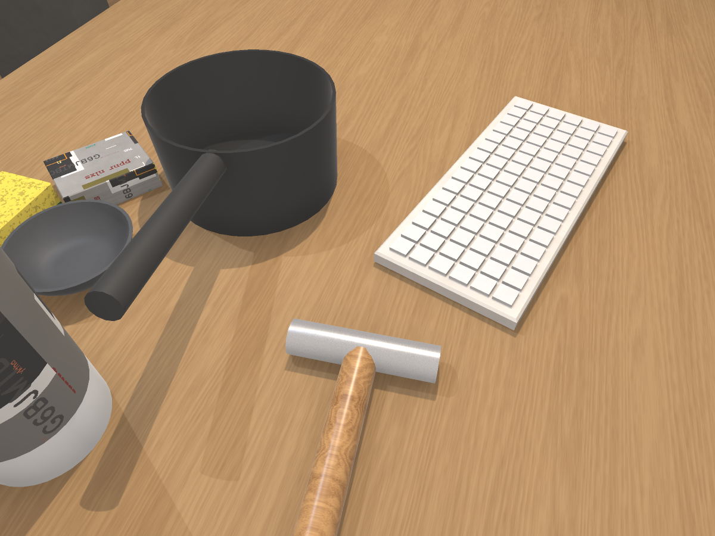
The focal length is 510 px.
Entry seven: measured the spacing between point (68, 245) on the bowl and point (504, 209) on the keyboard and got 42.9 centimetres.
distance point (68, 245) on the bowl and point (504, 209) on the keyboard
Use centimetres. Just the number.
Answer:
42.9
